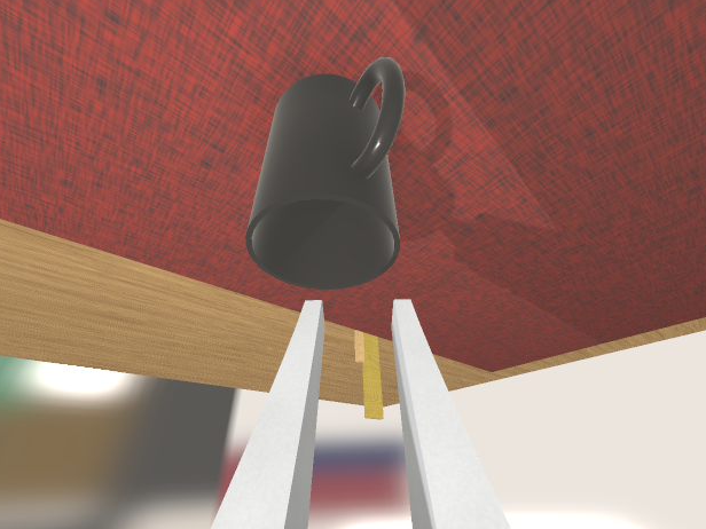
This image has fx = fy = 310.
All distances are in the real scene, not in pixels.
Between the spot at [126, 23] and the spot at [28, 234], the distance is 86 inches.
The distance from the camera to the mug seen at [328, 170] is 5 inches.
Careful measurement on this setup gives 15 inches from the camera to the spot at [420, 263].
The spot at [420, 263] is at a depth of 15 inches.
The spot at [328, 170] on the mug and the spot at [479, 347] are 24 inches apart.
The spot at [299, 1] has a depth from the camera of 7 inches.
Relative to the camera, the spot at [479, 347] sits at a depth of 25 inches.
